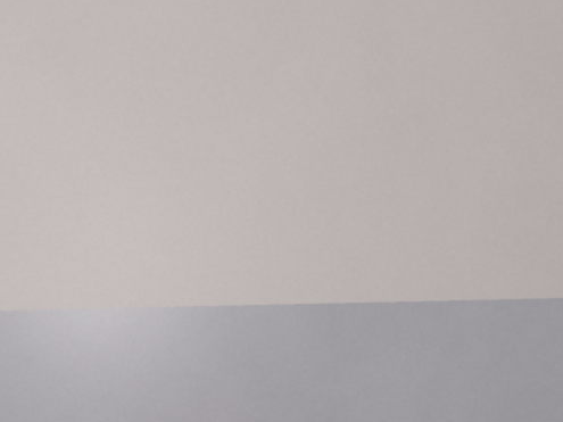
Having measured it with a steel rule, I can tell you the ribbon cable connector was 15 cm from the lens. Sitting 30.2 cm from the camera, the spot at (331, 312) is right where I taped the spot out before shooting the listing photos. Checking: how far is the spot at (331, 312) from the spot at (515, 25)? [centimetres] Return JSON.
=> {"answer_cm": 22.6}
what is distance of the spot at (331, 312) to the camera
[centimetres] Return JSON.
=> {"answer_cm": 30.2}
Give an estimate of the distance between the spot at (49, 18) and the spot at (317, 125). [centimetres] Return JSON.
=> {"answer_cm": 15.9}
